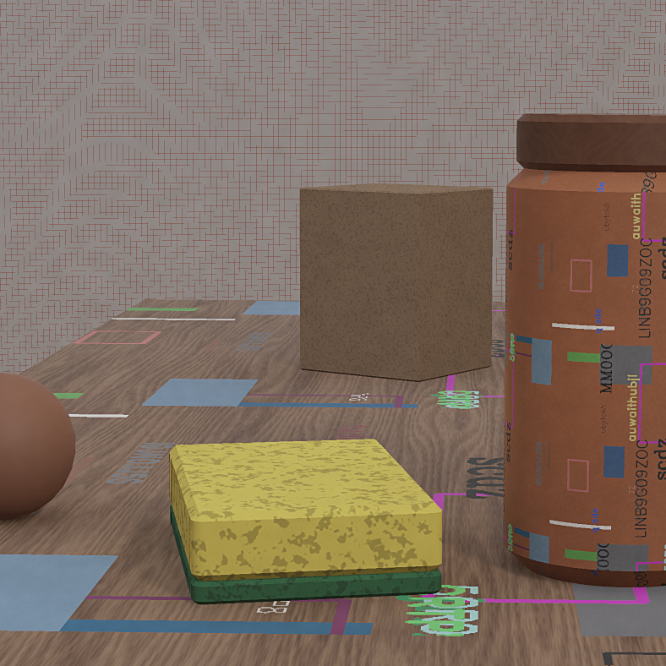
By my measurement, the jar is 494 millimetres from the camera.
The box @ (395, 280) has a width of 92 millimetres.
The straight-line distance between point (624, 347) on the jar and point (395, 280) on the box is 387 millimetres.
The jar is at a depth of 494 millimetres.
